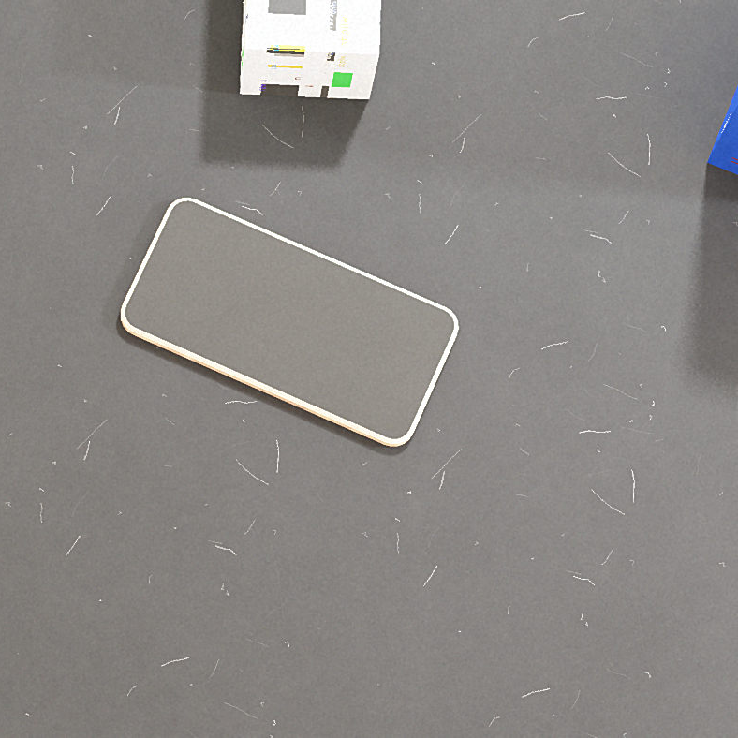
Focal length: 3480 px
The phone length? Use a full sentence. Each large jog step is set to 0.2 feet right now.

The overall length of the phone works out to 0.5 feet.

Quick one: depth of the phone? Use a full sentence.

Relative to the camera, the phone sits at a depth of 5.7 feet.

